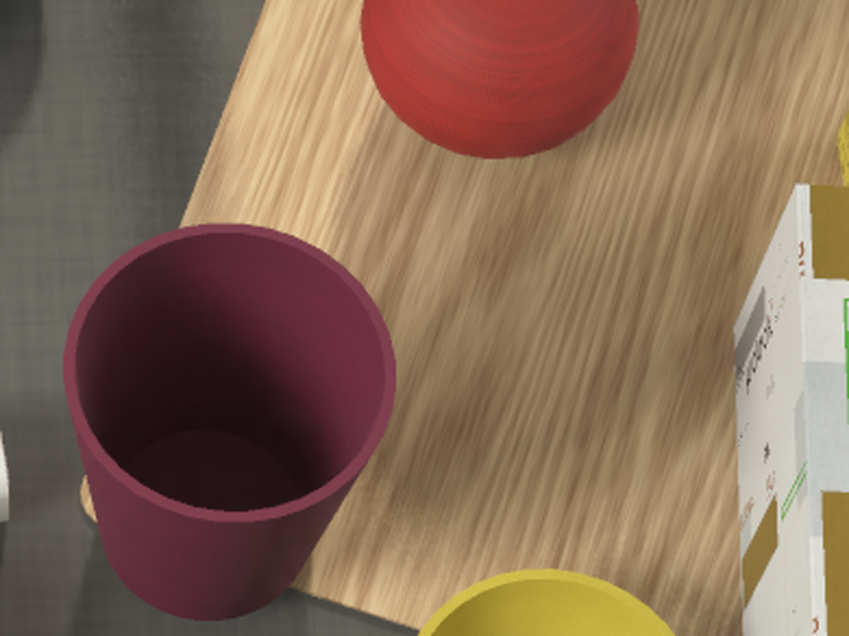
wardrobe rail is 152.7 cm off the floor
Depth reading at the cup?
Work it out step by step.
True size: about 8.5 cm
Edge pixels: (82, 453), (395, 377)
Apparent size = sqrt((395 - 82)^2 + (453 - 377)^2) = 322 px
Focal length: about 3630 px
Distance = focal length * true size / apparent size = 3630 * 8.5 / 322 = 95.8 cm
